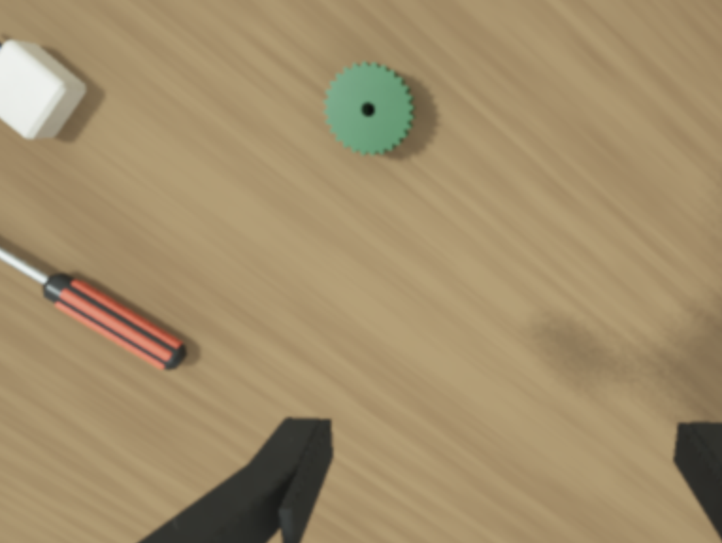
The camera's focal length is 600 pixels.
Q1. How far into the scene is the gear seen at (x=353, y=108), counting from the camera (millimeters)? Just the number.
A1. 260

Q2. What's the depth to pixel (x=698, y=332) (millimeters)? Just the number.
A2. 283

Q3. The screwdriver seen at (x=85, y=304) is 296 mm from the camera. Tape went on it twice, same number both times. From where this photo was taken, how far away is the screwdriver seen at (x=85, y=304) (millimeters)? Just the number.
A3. 296

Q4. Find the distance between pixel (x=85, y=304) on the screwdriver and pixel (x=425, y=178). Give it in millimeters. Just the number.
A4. 165

